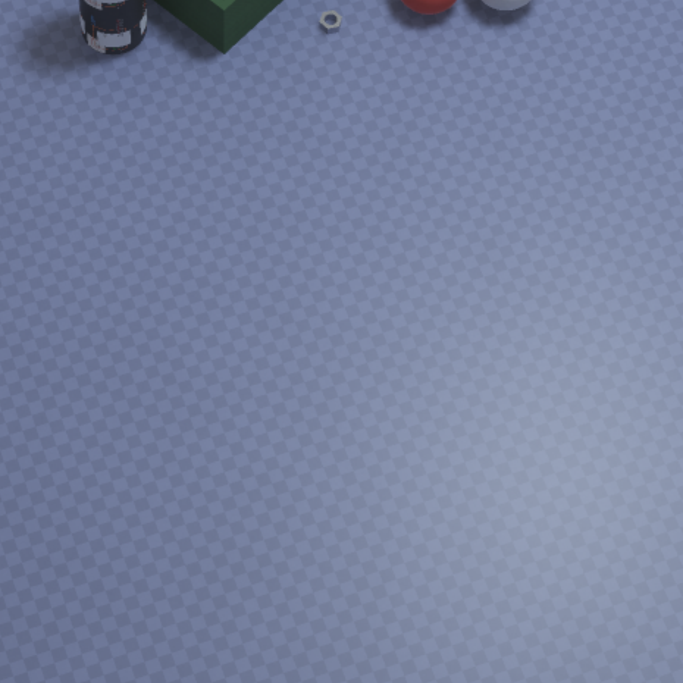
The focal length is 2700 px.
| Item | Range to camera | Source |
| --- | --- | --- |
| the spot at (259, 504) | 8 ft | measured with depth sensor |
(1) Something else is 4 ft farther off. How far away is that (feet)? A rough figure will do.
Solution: 12 ft.
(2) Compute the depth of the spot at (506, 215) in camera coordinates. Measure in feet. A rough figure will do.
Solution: 8 ft.
